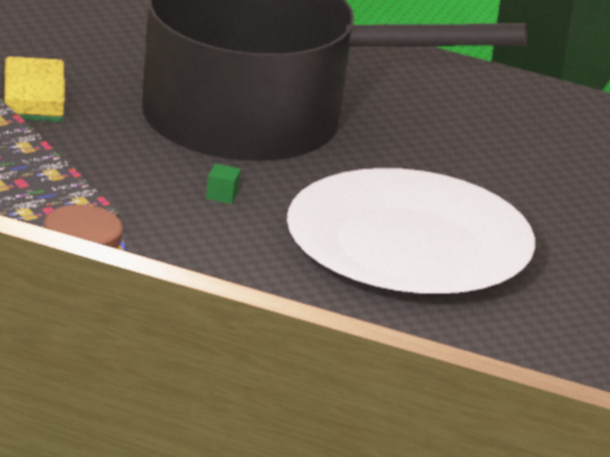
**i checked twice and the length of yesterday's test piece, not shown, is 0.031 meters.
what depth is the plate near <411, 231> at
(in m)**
3.04

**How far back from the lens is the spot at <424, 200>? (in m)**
3.09

